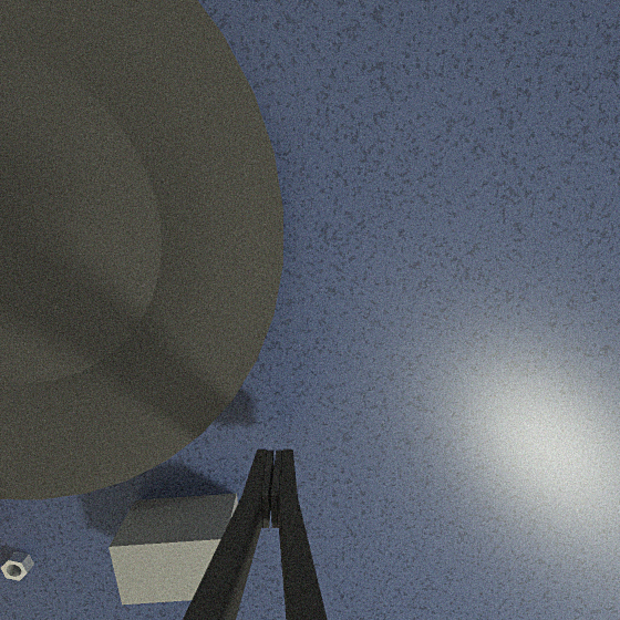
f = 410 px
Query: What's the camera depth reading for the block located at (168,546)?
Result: 5.8 in.
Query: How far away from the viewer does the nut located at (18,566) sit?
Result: 7 in.
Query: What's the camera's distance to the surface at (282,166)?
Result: 5.5 in.
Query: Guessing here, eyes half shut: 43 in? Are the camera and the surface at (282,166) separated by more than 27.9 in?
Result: No.
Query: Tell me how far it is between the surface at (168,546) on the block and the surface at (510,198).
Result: 6.9 in.
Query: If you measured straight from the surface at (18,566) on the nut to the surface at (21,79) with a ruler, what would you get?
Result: 7.7 in.
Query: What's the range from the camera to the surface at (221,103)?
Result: 4.8 in.
